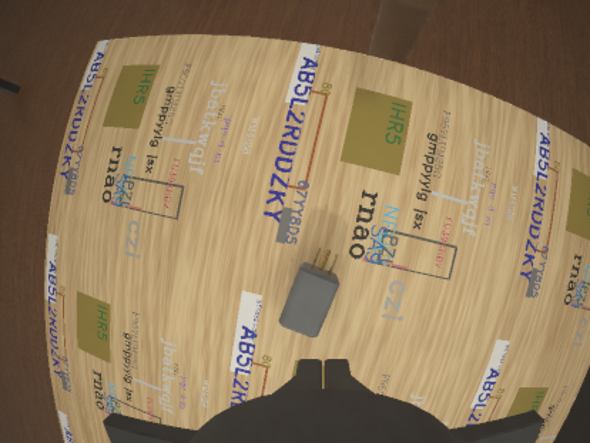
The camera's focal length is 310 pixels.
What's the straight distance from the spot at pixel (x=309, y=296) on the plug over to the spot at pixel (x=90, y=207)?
22.6 centimetres
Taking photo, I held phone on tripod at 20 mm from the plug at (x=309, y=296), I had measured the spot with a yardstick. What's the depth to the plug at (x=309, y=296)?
That 20 mm doesn't fit this picture. I'd estimate 19.9 centimetres.
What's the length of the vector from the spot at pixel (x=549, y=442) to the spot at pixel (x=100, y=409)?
54 centimetres
